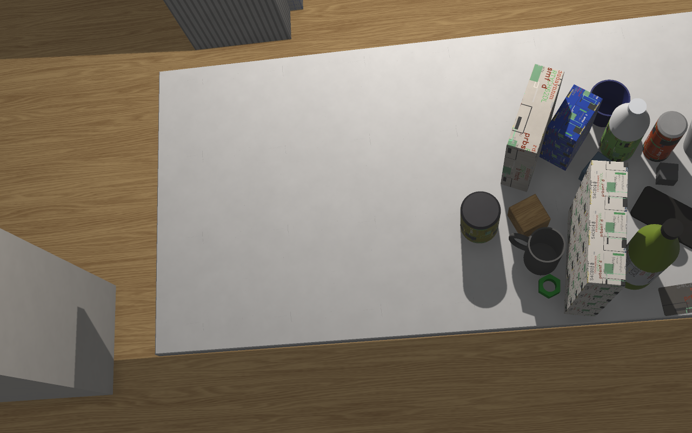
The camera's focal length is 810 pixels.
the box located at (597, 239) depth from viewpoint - 1.27 meters
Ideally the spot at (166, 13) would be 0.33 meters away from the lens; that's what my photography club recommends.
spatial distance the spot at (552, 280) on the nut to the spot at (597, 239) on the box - 0.28 meters
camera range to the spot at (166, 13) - 2.94 meters
